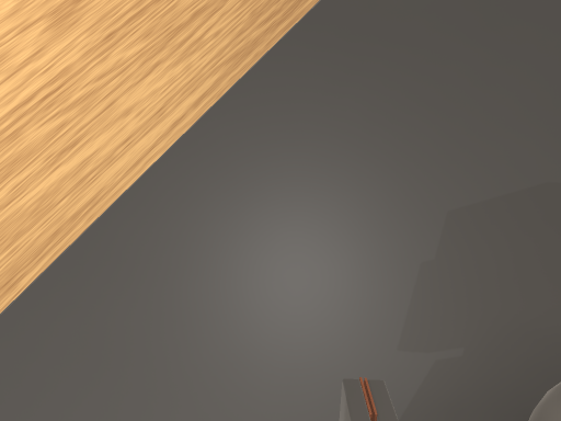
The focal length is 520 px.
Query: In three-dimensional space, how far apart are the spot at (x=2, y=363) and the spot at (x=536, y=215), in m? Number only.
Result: 0.23
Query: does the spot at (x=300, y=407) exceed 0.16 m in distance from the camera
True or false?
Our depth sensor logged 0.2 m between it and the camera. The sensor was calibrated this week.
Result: true
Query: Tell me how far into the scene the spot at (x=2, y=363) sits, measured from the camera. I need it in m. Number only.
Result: 0.21
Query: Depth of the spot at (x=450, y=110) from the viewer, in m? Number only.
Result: 0.27
